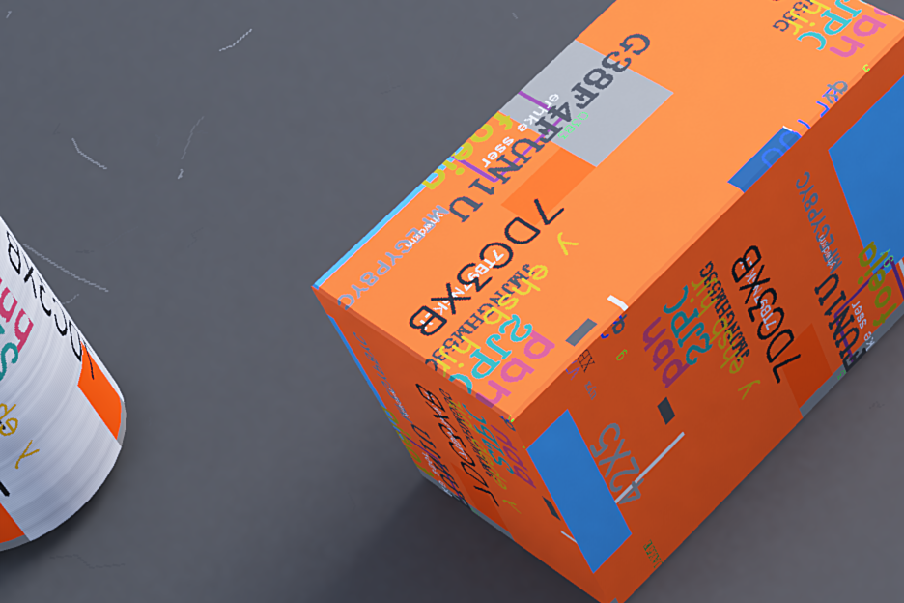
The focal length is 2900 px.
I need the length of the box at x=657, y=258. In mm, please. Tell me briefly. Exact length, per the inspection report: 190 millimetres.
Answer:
Along its longest axis, the box at x=657, y=258 measures 190 mm.
